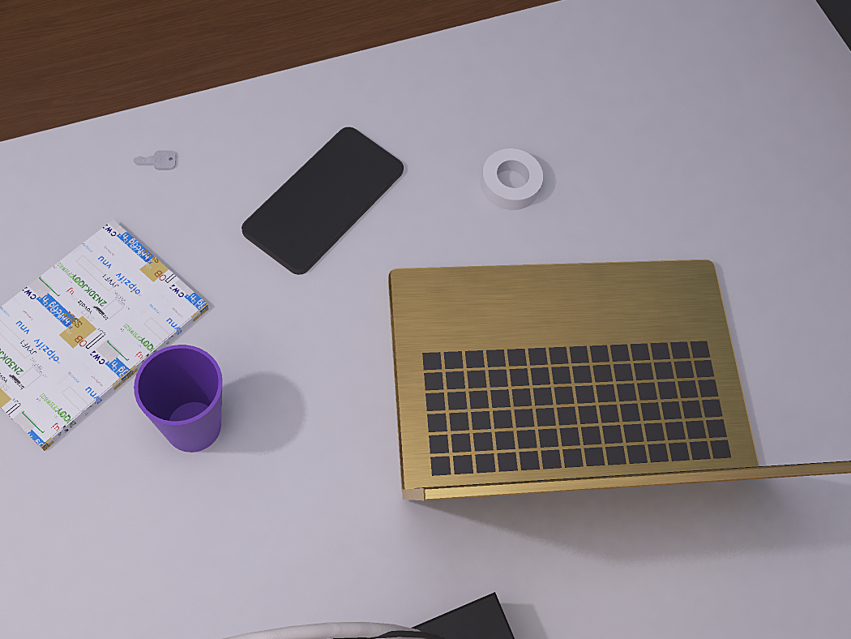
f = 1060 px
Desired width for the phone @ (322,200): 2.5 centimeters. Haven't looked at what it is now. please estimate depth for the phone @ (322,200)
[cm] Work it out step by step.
Actual span ≈ 7.7 cm
Edges: (295, 172), (350, 226)
Span in pixels = √((350 − 295)² + (226 − 172)²) = 77 px
Distance from the camera = focal length × actual span / span in pixels = 1060 × 7.7 / 77 = 106.0 cm
